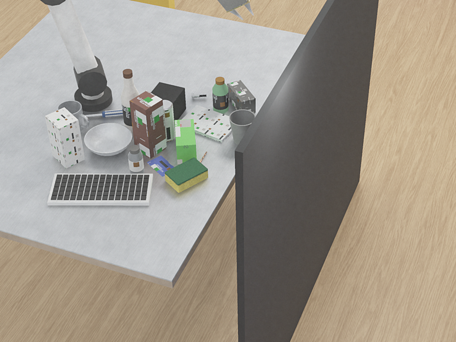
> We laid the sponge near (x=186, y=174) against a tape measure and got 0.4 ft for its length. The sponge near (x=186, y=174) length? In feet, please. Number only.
0.4
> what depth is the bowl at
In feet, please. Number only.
9.4
